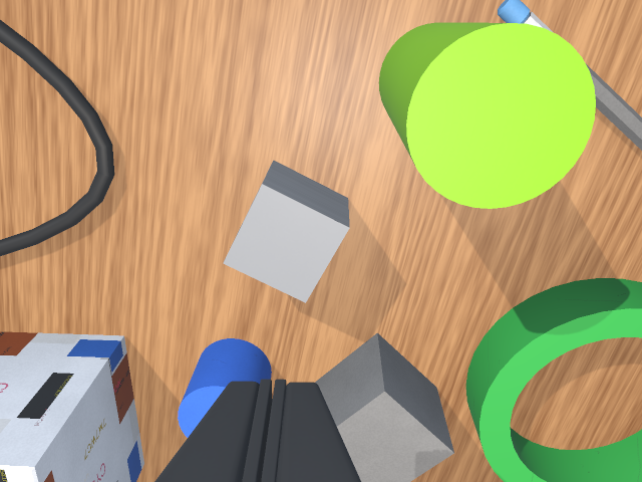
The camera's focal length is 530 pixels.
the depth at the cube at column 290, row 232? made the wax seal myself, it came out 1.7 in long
approx. 6.9 in

